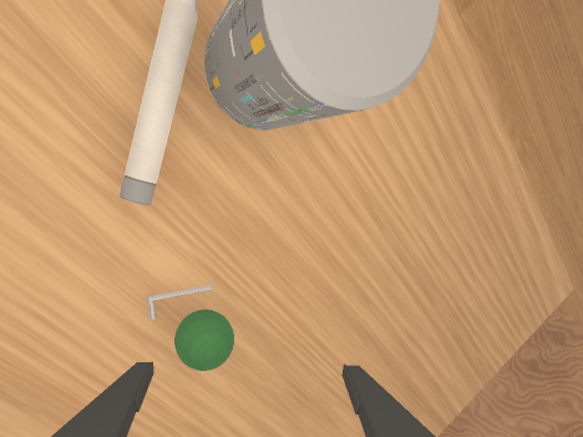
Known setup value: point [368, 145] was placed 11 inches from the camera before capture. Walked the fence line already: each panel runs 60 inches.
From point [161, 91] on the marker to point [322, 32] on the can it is 4 inches.
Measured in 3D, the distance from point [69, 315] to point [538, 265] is 17 inches.
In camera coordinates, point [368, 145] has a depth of 11 inches.
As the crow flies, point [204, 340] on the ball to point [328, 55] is 7 inches.
